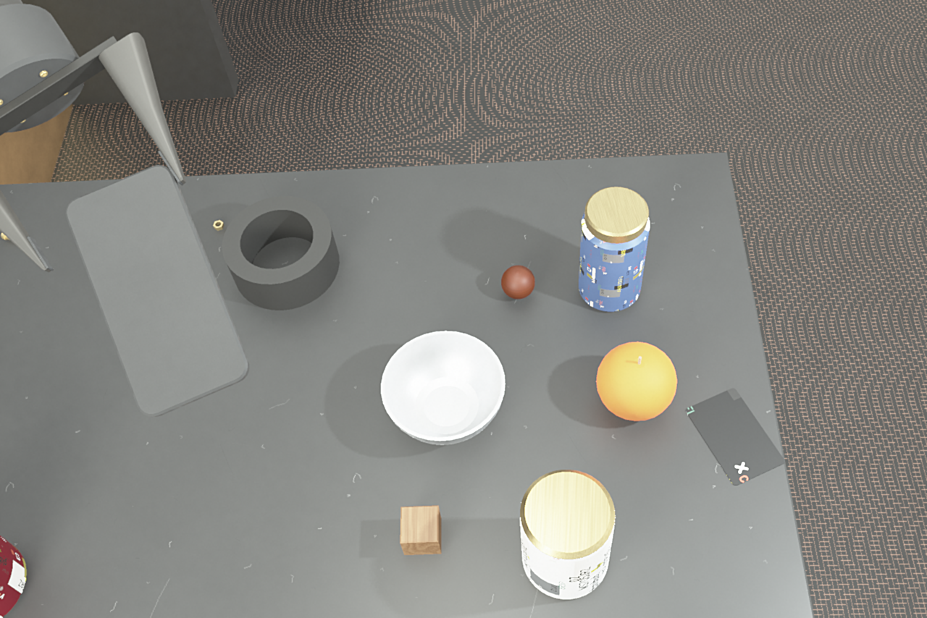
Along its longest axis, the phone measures 6 inches.
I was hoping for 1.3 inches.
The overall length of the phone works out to 6 inches.
